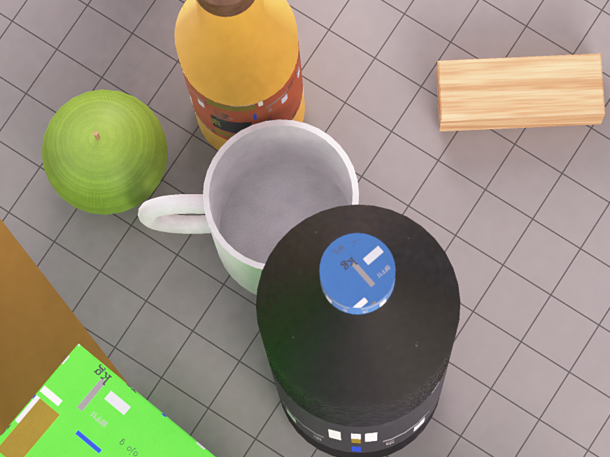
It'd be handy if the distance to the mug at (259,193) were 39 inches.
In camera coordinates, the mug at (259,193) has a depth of 46 inches.
